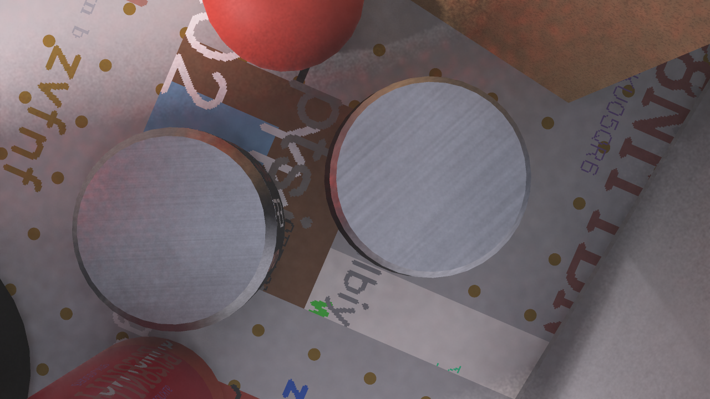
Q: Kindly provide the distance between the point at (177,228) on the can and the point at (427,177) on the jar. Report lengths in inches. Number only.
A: 5
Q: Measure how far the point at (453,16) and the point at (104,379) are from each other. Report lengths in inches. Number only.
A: 8
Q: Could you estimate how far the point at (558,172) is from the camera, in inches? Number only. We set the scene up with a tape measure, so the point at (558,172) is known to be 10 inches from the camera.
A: 10
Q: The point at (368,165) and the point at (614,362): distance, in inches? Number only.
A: 4
